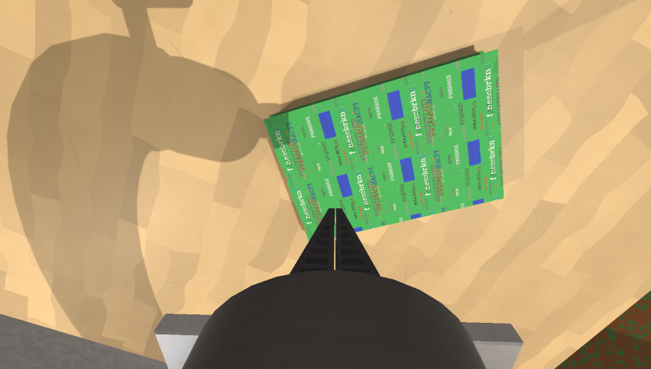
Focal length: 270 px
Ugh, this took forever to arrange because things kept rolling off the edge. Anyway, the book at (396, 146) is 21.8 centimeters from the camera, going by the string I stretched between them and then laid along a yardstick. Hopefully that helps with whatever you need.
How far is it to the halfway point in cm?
10.9 centimeters
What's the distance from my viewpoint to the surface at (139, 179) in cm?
25.9 centimeters
